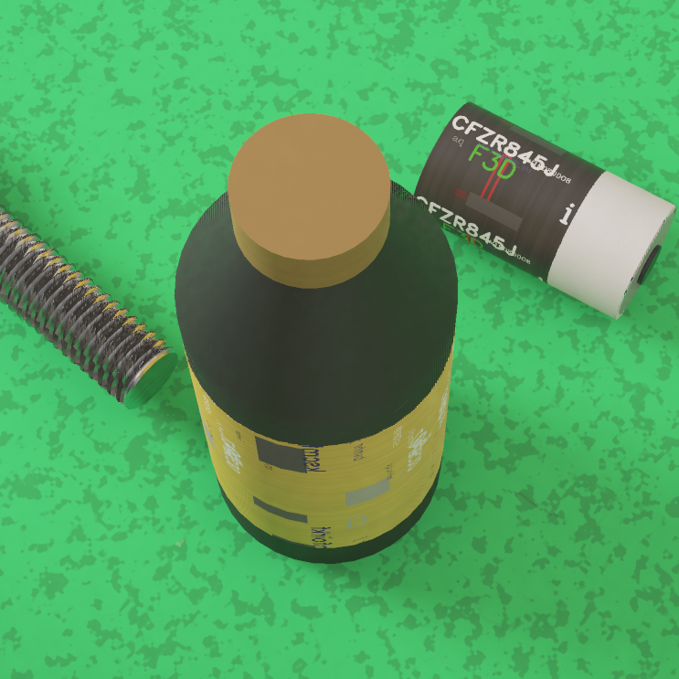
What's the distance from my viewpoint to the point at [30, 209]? Estimated at 0.53 m.
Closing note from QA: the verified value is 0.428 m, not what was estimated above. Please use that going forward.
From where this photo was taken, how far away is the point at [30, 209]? The depth is 0.428 m.
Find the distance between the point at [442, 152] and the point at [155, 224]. It comes to 0.067 m.
